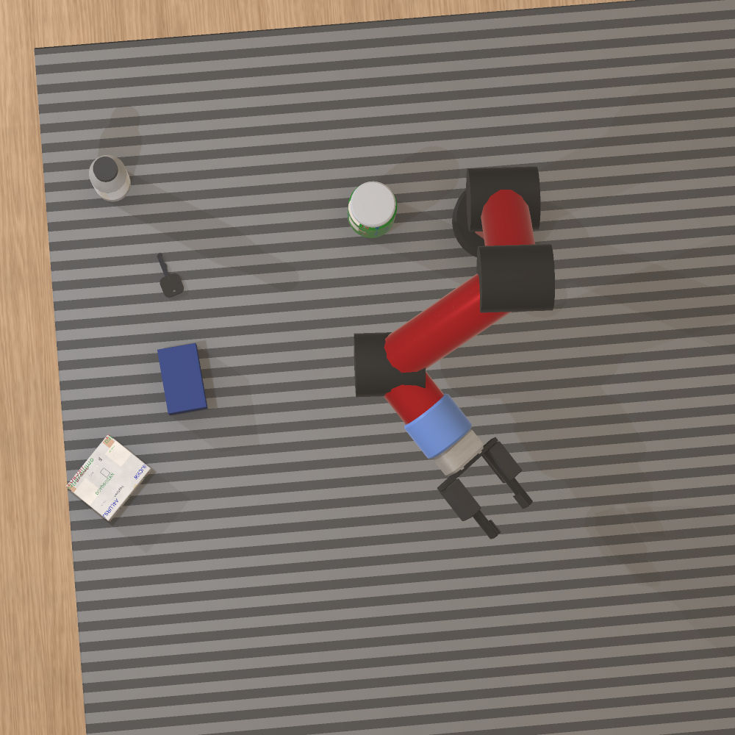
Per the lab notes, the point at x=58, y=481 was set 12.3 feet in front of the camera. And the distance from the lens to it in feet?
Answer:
12.3
